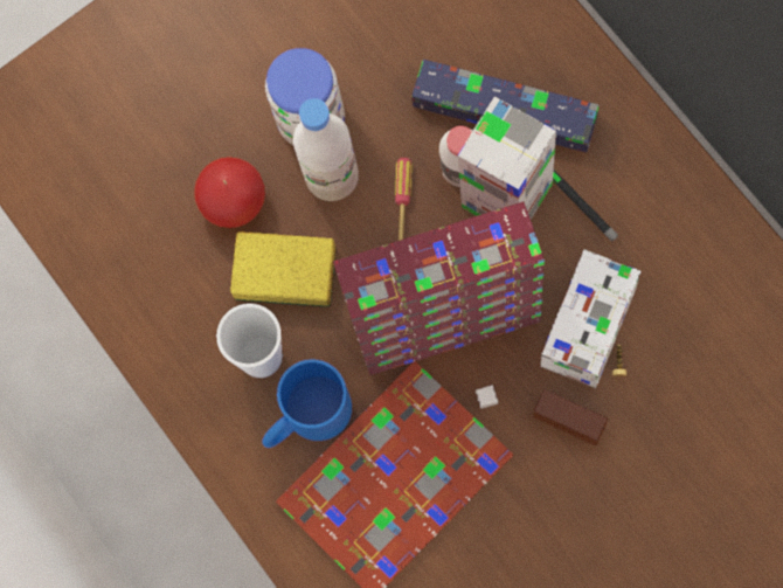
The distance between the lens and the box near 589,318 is 227 cm.
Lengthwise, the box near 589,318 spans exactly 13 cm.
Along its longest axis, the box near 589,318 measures 13 cm.
